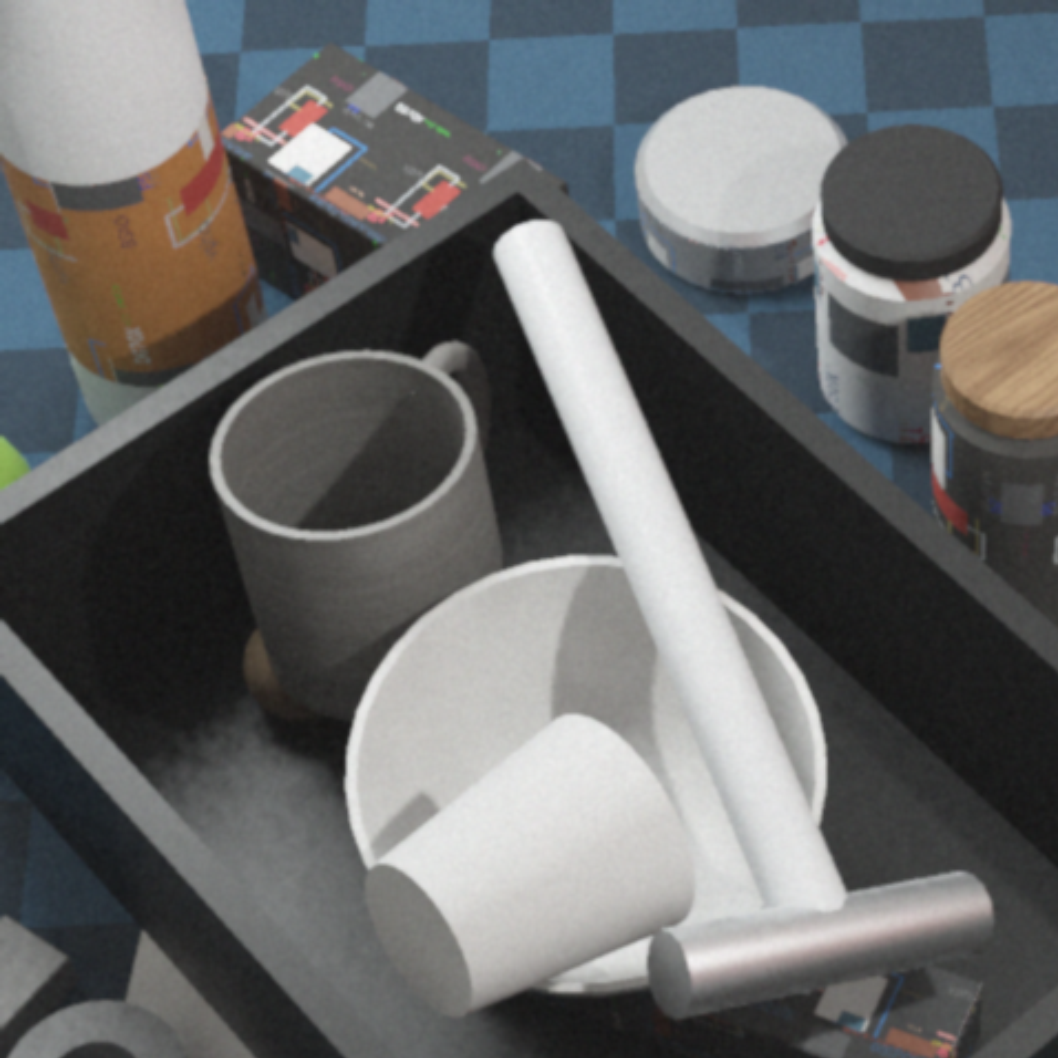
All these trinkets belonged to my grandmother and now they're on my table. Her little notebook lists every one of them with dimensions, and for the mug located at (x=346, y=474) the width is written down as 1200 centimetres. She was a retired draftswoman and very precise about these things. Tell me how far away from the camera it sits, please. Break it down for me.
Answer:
1200 centimetres can't be right, so I'll go by the picture.
Real size: about 8.5 cm
Opposite edges: (235, 546), (493, 523)
Size in pixels = sqrt((493 - 235)^2 + (546 - 523)^2) = 259 px
Focal length: about 3170 px
Distance = focal length * real size / size in pixels = 3170 * 8.5 / 259 = 104.0 cm
